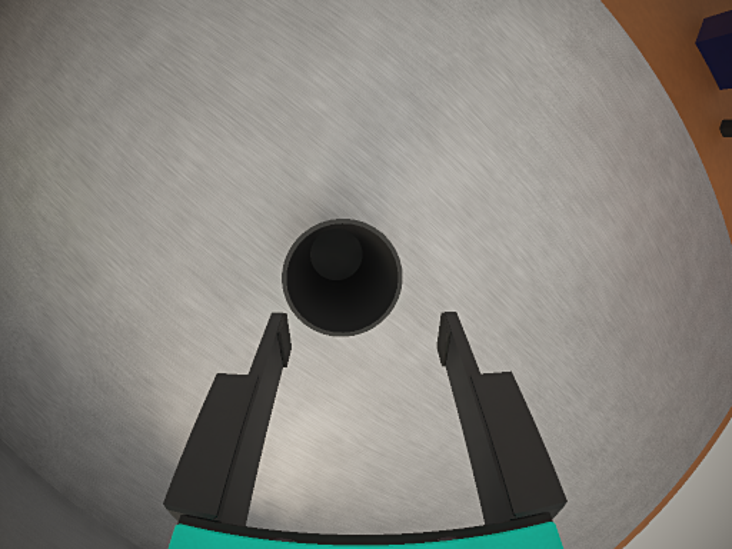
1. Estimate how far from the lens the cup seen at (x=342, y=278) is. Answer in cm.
32.7
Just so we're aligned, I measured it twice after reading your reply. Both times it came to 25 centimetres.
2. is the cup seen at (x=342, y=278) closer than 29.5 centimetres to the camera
Yes.
